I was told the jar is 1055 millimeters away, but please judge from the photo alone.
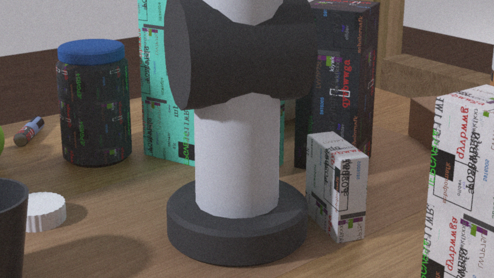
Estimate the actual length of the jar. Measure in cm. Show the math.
Depth ≈ 83.9 cm
Edge pixels: (90, 38), (96, 167)
Size in the image = √((96 - 90)² + (167 - 38)²) = 129 px
Focal length ≈ 720 px
Real size = depth × size in the image / focal length = 83.9 × 129 / 720 = 15.0 cm
